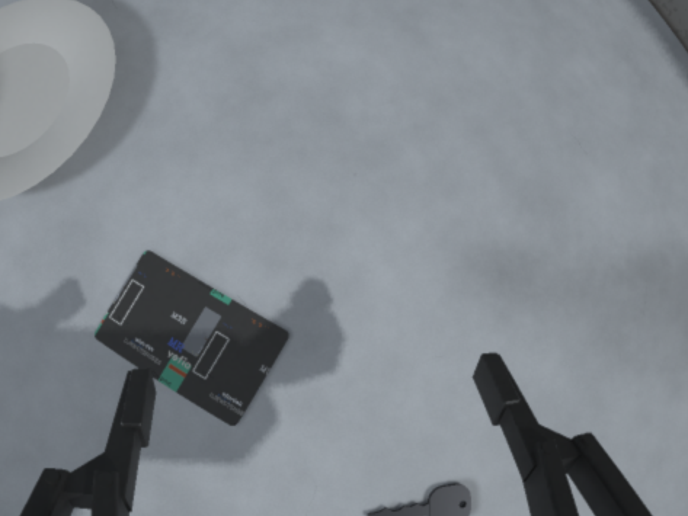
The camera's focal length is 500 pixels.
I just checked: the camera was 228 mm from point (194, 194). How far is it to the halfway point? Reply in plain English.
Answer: It works out to 114 mm.
